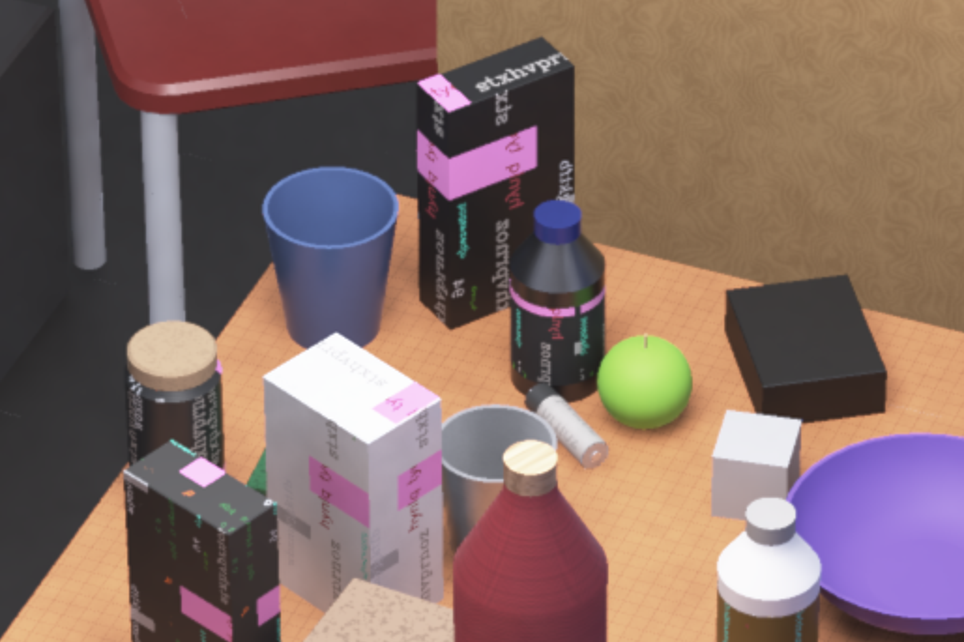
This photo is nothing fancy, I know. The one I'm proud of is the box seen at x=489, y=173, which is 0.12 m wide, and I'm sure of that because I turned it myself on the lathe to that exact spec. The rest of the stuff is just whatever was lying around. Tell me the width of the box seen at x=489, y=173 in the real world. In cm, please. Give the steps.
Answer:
Physical size = 12.0 cm (given)
There's nothing to calculate: the width is 12.0 cm.
